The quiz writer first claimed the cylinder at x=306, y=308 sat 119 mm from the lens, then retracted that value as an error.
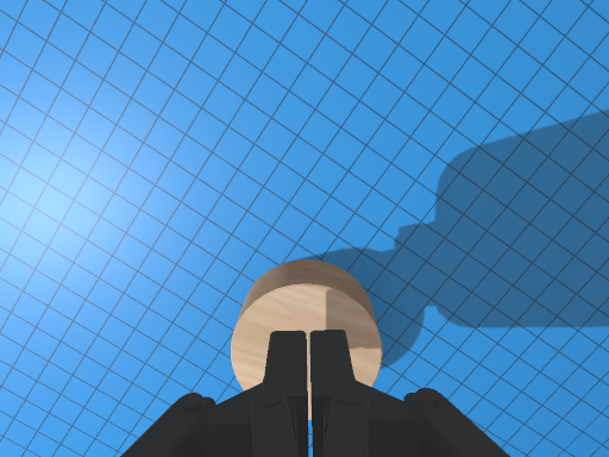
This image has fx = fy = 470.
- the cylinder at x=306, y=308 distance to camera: 141 mm
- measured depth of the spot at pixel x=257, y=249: 161 mm
